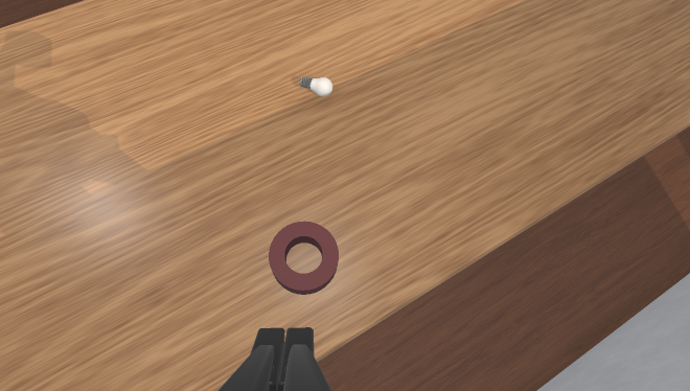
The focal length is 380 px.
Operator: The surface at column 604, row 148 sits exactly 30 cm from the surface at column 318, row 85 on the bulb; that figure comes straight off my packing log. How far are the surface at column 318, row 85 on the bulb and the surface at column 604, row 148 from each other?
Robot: 30 cm
